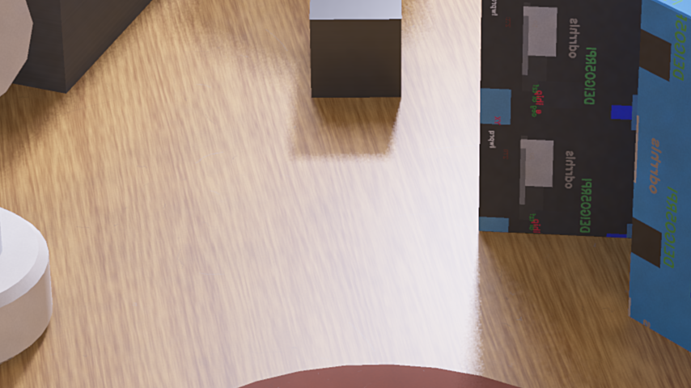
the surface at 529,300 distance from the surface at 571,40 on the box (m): 0.11
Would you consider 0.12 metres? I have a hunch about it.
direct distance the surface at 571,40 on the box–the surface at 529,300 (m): 0.11
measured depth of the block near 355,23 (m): 1.48
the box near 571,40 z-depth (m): 1.34
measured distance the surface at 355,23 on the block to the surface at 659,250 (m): 0.24
